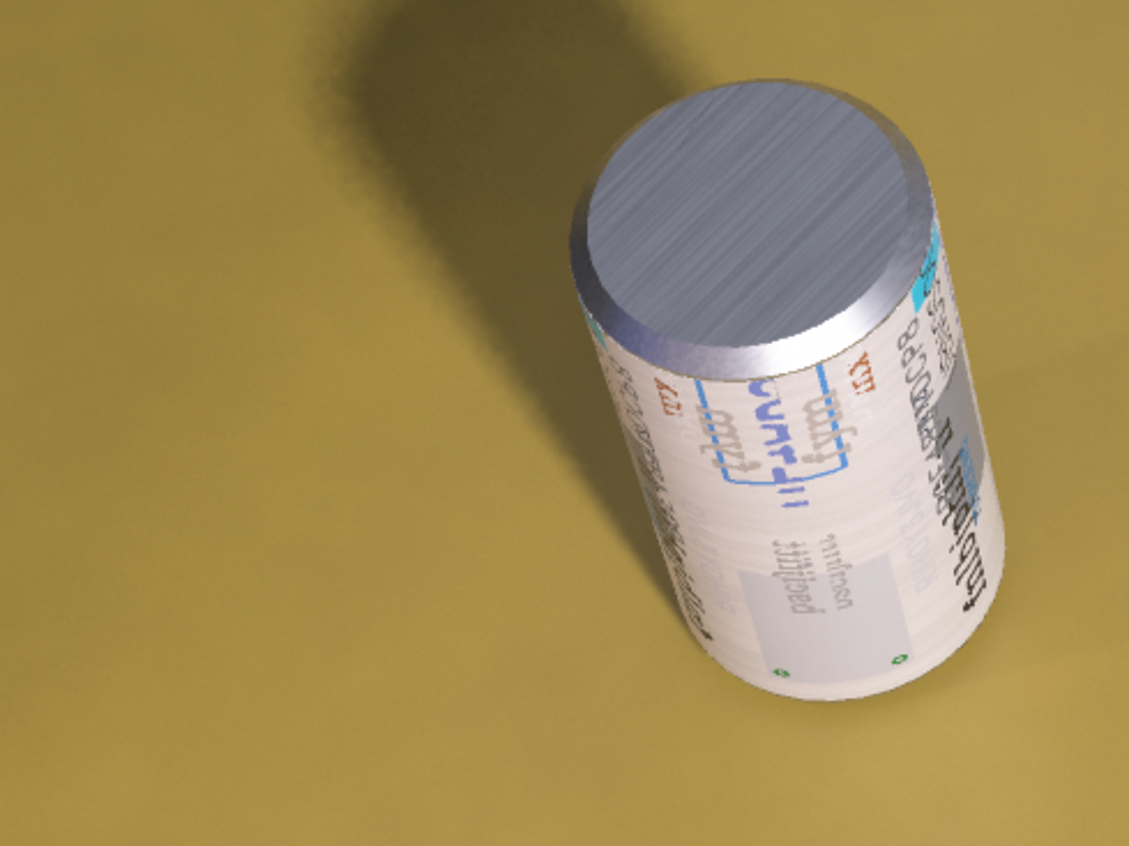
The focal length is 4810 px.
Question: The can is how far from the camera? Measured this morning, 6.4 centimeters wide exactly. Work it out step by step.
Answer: Physical size = 6.4 cm, as given
Endpoints: (626, 437), (964, 344)
Size in pixels = √((964 − 626)² + (437 − 344)²) = 351 px
Depth = focal length × physical size ÷ size in pixels = 4810 × 6.4 ÷ 351 = 87.7 cm
